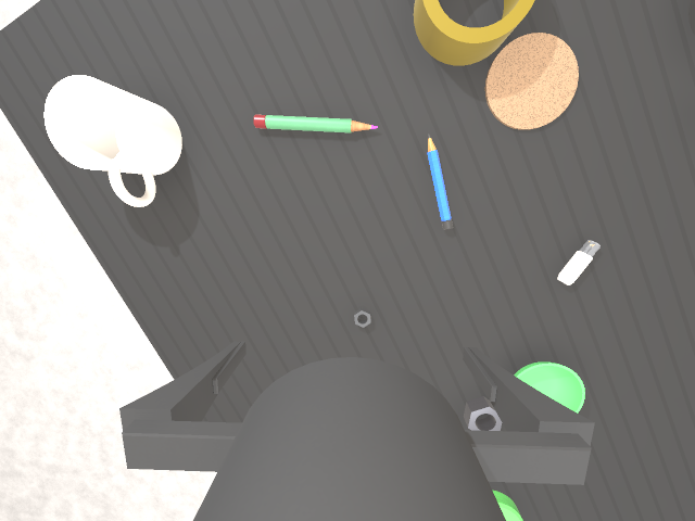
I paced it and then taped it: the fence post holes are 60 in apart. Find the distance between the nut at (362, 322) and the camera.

15 in

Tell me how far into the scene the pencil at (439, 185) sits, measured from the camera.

13 in

